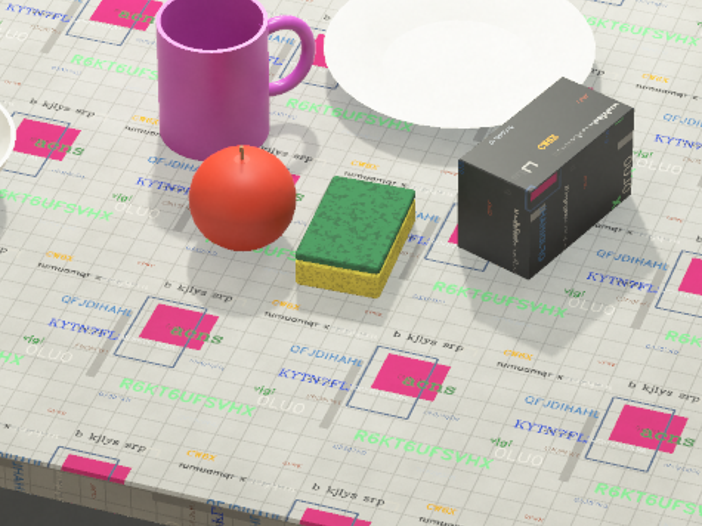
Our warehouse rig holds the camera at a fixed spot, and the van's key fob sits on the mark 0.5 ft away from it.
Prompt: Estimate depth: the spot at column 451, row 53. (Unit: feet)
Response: 11.4

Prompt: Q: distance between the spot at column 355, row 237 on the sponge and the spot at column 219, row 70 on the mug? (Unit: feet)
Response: 0.5

